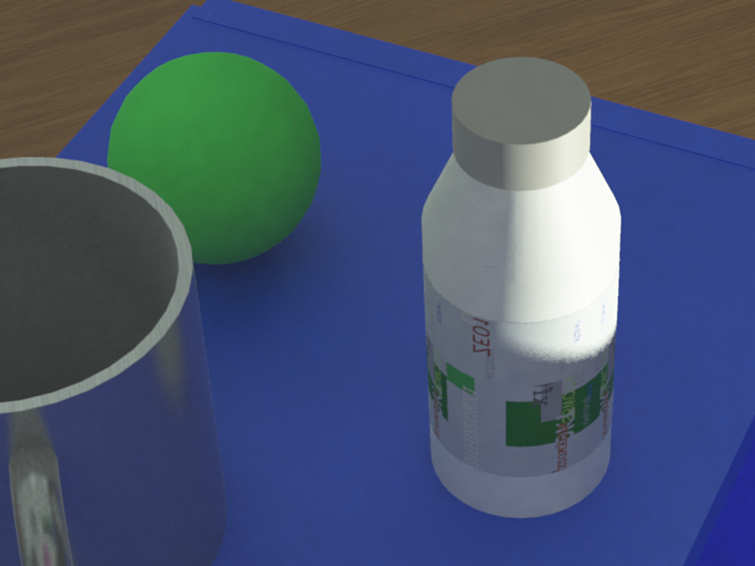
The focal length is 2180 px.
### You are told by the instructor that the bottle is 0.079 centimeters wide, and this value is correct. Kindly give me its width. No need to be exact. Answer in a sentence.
0.079 centimeters can't be right. It looks like about 4 centimeters.

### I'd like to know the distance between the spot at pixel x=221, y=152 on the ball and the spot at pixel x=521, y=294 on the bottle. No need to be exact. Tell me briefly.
Just about 11 centimeters.

